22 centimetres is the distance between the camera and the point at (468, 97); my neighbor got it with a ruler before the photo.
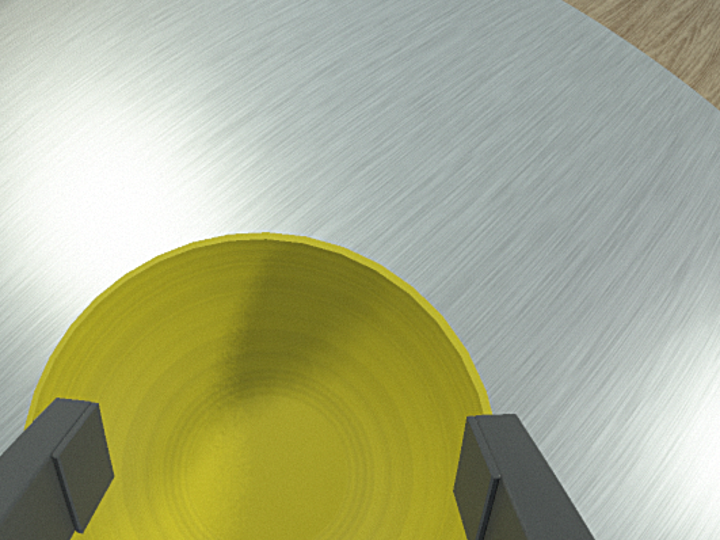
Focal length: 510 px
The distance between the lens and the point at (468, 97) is 22 centimetres.
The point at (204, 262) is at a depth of 14.5 centimetres.
